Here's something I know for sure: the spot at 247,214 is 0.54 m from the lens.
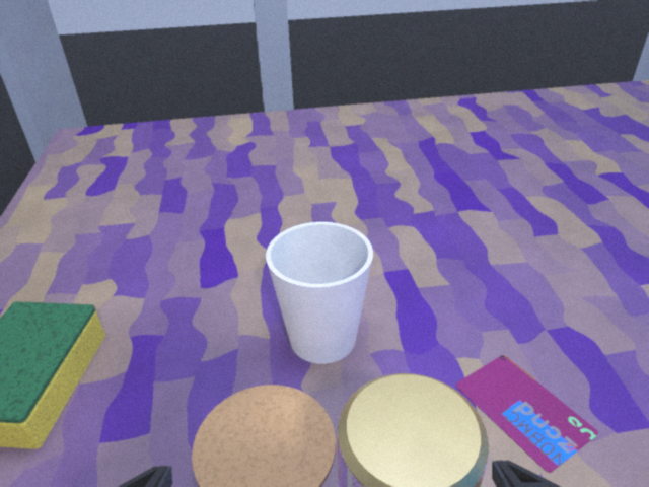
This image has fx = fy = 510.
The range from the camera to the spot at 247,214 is 0.54 m.
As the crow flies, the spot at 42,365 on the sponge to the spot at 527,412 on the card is 0.32 m.
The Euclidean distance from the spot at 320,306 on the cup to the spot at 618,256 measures 0.304 m.
